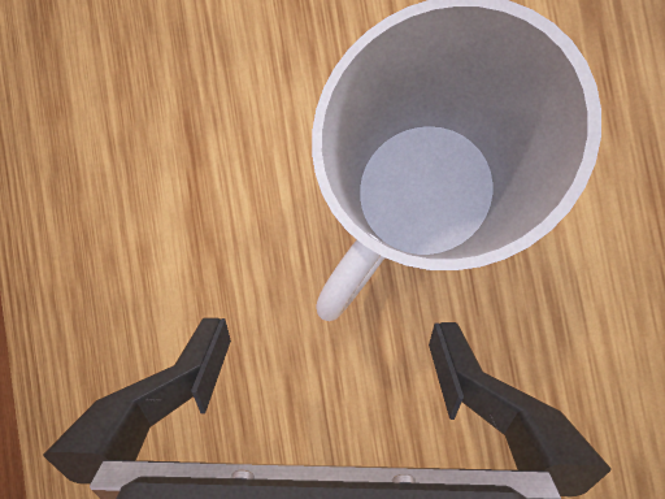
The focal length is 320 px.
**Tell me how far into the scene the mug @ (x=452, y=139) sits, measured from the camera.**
17 cm

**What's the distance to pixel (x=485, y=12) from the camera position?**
8.7 cm

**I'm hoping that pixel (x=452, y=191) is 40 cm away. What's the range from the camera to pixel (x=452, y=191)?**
17 cm

